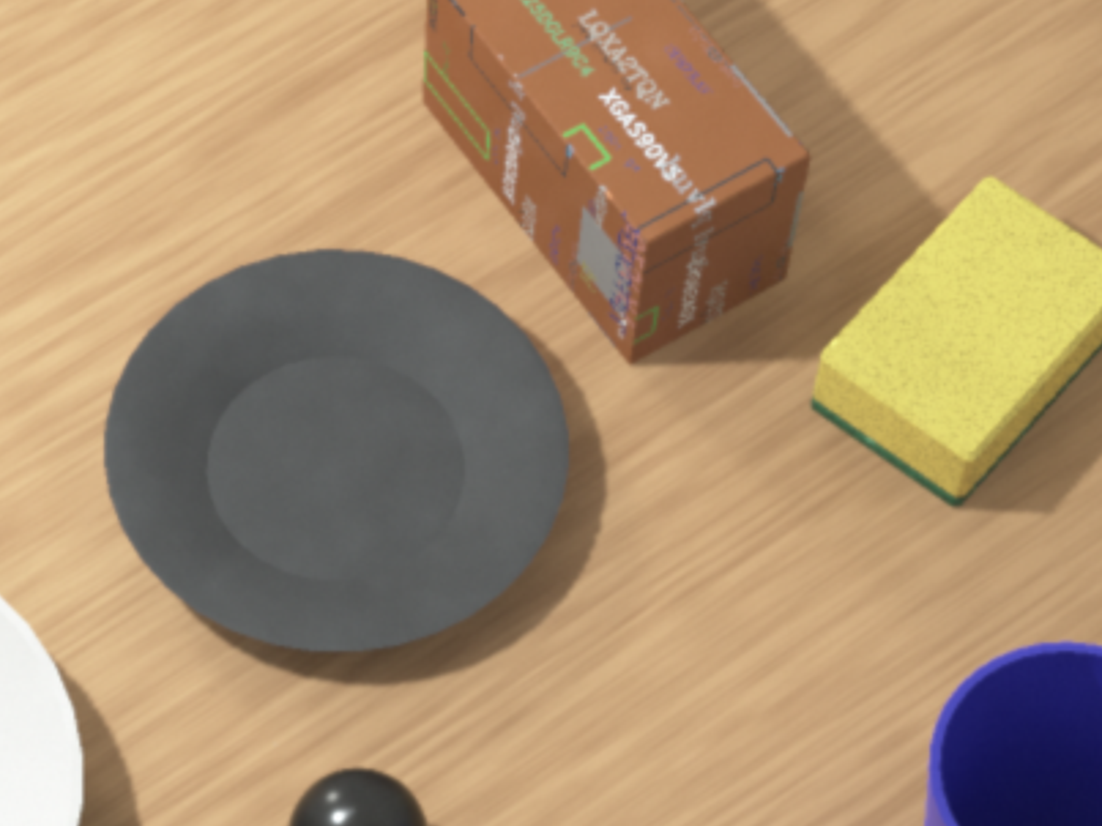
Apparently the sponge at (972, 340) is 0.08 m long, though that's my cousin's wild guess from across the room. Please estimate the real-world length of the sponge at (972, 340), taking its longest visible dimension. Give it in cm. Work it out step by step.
Depth: about 123.7 cm
Edges: (872, 451), (1071, 229)
Apparent span = sqrt((1071 - 872)^2 + (451 - 229)^2) = 298 px
Focal length: about 3860 px
True span = depth * apparent span / focal length = 123.7 * 298 / 3860 = 9.5 cm
